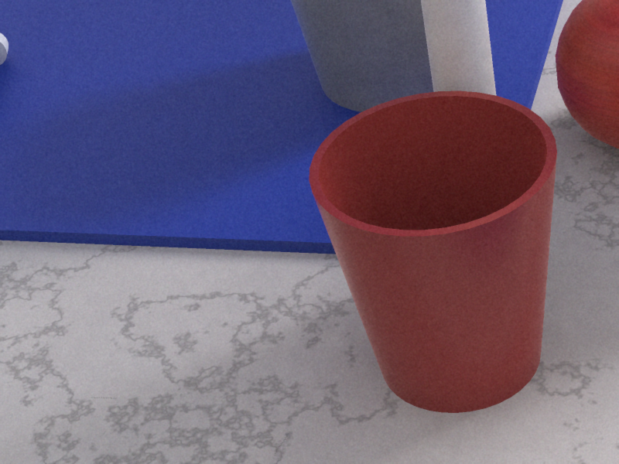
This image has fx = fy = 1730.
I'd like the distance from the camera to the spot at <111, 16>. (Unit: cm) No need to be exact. 80 cm.
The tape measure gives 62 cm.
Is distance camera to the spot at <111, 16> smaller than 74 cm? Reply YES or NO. YES.
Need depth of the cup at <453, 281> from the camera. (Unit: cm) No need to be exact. 40 cm.
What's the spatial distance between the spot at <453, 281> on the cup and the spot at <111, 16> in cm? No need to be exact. 26 cm.
